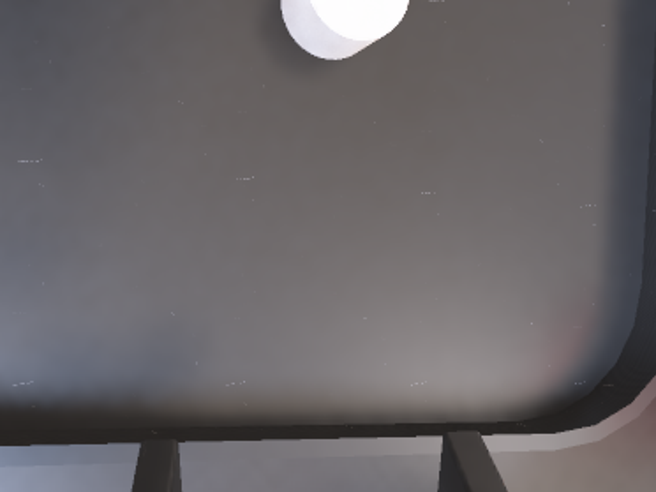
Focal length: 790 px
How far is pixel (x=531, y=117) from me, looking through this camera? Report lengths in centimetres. 28.3 centimetres
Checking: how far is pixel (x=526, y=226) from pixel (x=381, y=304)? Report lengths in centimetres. 6.1 centimetres
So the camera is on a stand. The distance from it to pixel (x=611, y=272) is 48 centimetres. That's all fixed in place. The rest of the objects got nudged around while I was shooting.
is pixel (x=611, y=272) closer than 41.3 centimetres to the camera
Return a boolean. False
